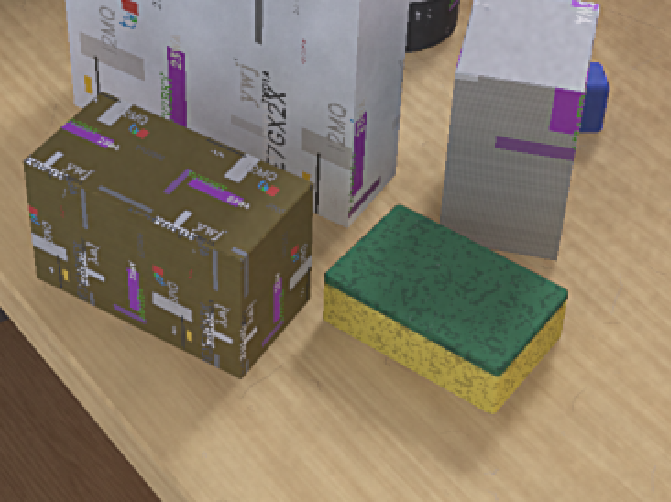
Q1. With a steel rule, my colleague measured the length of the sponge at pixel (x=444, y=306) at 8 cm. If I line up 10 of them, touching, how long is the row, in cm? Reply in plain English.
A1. It works out to 80 cm.

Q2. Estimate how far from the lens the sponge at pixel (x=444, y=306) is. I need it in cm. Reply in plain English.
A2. That's 61 cm.

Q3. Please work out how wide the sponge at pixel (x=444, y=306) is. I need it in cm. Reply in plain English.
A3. 5 cm

